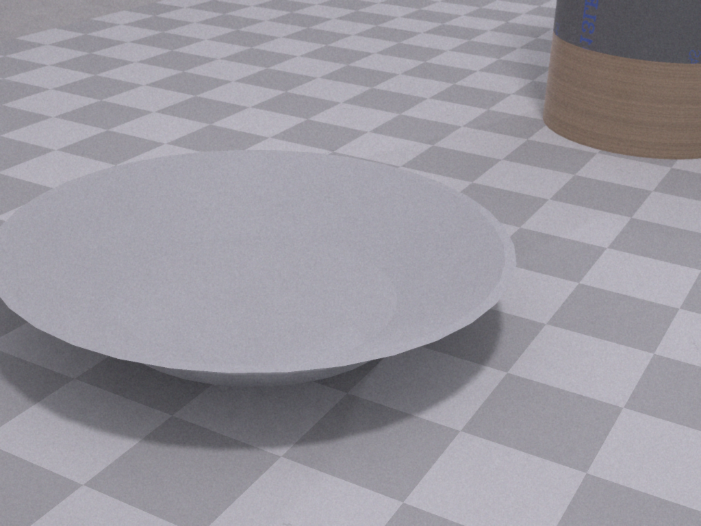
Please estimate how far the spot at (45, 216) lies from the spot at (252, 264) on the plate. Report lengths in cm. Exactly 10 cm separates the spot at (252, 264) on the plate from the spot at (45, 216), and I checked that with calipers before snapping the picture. Based on your figure, 10 cm.
